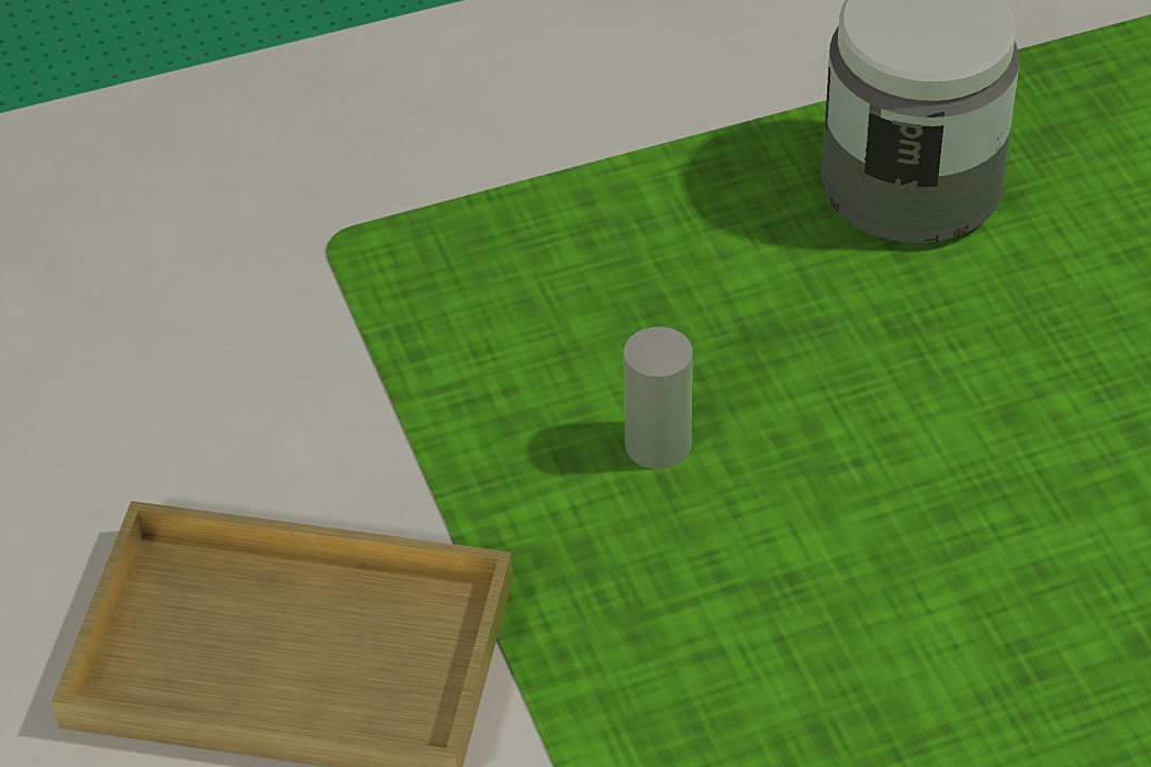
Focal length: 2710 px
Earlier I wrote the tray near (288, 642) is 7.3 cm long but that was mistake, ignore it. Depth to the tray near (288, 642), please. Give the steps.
Actual span ≈ 16.7 cm
Edge pixels: (87, 611), (488, 669)
Span in the image = √((488 - 87)² + (669 - 611)²) = 405 px
Distance from the camera = focal length · actual span / span in the image = 2710 · 16.7 / 405 = 111.7 cm
